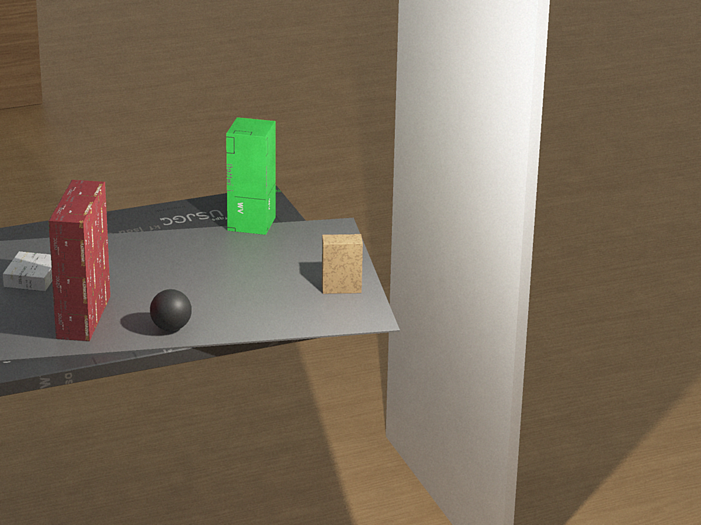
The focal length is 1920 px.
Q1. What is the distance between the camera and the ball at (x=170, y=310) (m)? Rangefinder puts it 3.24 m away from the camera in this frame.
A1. 3.24

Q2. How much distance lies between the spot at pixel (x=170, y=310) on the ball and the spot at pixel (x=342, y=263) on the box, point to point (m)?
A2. 0.33

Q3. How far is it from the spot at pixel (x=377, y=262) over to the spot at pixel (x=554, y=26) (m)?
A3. 1.84

